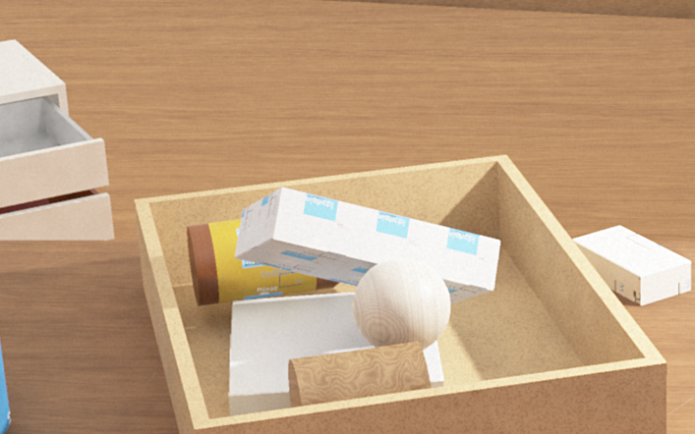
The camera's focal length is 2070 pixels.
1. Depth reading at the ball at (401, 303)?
around 138 cm
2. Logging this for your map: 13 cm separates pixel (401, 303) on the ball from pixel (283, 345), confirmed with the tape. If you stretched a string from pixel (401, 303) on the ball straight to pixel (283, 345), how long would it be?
13 cm
